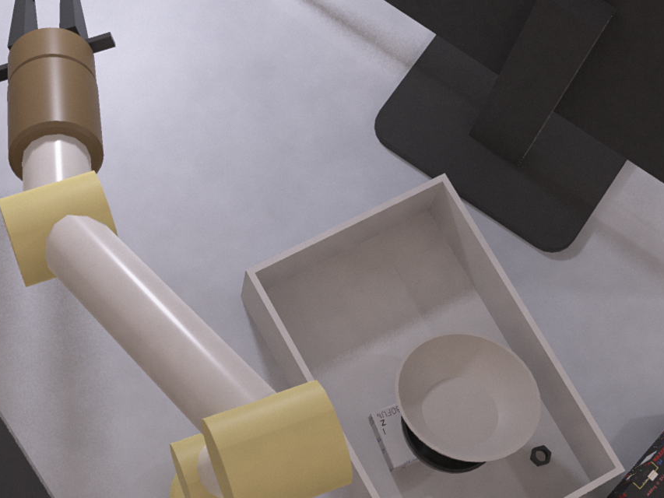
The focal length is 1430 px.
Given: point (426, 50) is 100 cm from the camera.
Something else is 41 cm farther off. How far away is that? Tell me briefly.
That comes to 141 cm.
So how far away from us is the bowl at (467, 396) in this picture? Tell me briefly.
It's 88.6 cm away.
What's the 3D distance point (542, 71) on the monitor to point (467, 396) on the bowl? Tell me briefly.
20.5 cm
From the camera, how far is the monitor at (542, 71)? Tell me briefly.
Depth: 86.2 cm.
